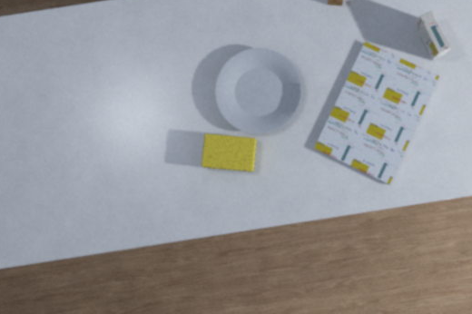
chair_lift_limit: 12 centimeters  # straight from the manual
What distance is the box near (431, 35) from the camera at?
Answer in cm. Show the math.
Real span ≈ 8.7 cm
Edges: (422, 16), (442, 55)
Span in pixels = √((442 - 422)² + (55 - 16)²) = 44 px
Focal length ≈ 690 px
Distance from the camera = focal length · real span / span in pixels = 690 · 8.7 / 44 = 136.4 cm
